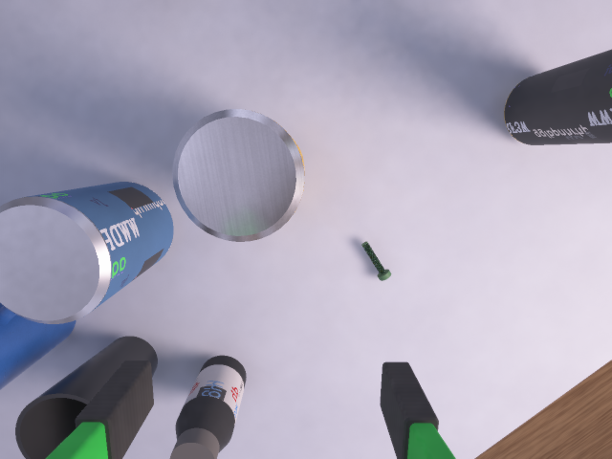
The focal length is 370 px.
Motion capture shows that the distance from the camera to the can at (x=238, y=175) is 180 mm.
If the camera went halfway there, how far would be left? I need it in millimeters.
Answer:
90 mm
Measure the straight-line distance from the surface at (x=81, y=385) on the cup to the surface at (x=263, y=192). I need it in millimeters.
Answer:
189 mm
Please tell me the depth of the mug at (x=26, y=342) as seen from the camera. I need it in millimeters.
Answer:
266 mm
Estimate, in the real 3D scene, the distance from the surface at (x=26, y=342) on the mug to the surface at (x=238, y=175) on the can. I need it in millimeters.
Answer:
217 mm
